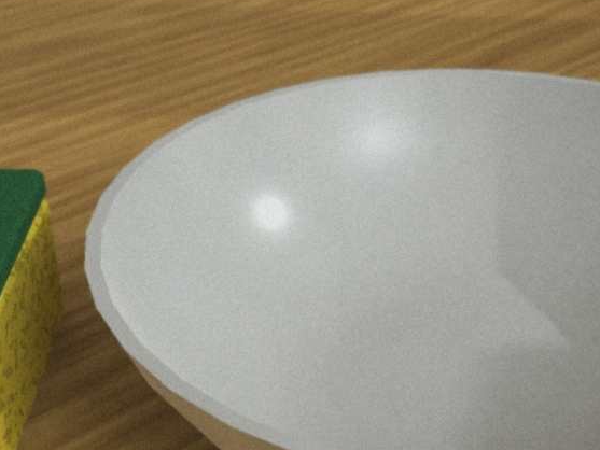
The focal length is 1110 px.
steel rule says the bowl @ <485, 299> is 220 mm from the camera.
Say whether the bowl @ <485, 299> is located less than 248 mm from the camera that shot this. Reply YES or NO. YES.
